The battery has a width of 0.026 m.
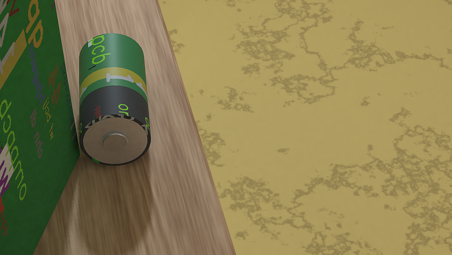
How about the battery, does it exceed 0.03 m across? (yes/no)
No
